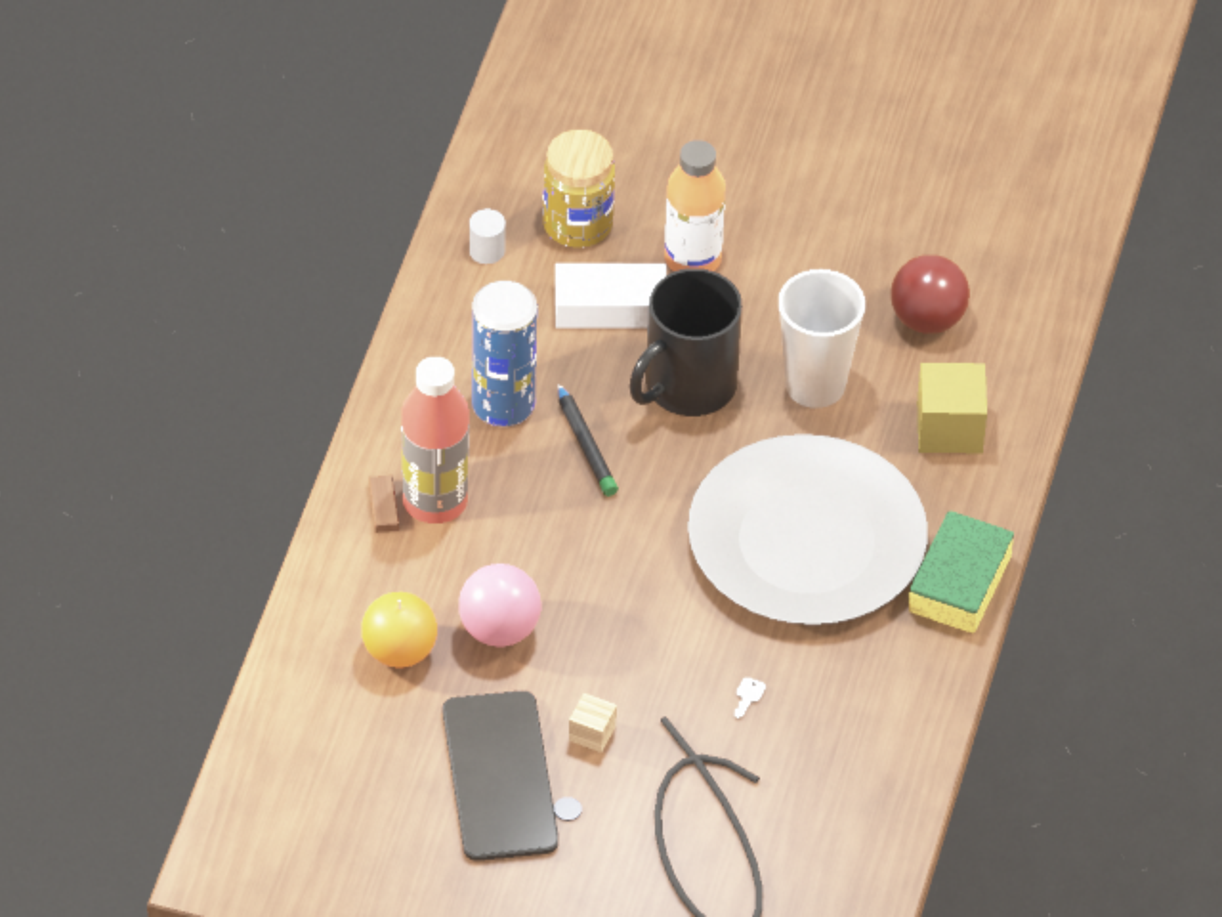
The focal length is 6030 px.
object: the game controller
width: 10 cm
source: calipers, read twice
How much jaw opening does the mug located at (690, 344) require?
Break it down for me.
Depth ≈ 498.4 cm
Endpoints: (647, 331), (738, 352)
Apparent span = √((738 - 647)² + (352 - 331)²) = 93 px
Actual span = depth · apparent span / focal length = 498.4 · 93 / 6030 = 7.7 cm
